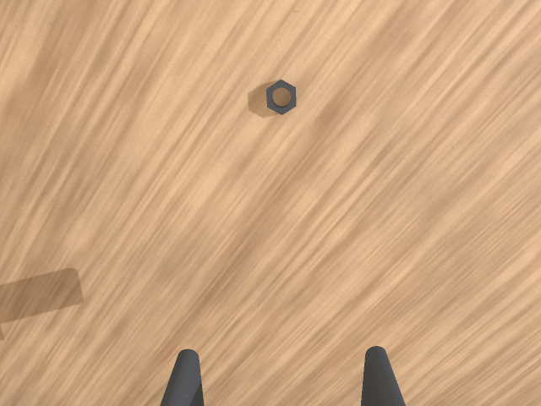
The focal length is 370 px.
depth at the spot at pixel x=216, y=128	0.17 meters
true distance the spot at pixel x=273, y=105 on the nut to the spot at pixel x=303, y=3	0.04 meters
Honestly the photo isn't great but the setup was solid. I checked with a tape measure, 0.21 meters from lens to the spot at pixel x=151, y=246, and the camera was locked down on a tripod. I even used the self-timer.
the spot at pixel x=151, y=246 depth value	0.21 meters
